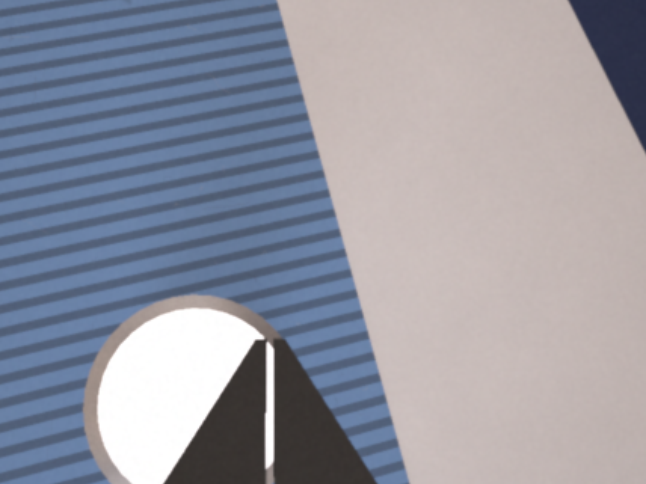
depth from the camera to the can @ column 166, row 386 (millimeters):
148
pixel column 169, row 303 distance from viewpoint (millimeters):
155
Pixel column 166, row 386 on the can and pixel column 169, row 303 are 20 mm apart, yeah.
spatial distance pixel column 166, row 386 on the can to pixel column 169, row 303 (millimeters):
20
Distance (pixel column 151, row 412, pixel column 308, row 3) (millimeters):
243
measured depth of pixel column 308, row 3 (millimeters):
327
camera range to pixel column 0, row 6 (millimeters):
295
